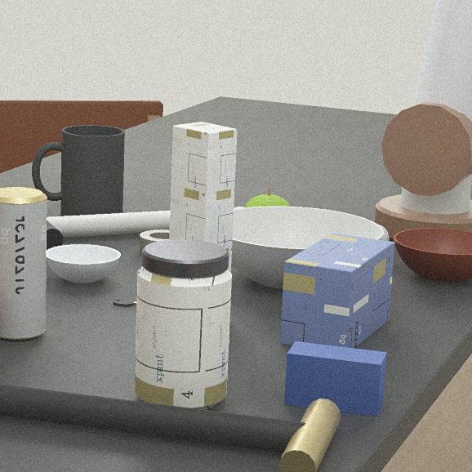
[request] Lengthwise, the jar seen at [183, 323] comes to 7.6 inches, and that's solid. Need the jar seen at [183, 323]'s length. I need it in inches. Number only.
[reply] 7.6
